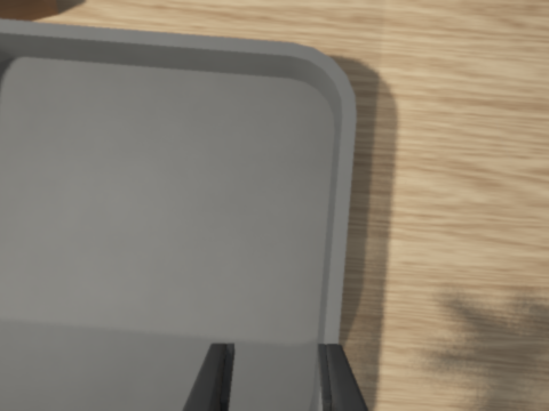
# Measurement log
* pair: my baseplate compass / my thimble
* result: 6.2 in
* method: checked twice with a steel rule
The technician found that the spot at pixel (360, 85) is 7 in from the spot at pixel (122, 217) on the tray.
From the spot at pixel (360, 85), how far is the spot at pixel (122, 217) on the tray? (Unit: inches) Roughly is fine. 7 in
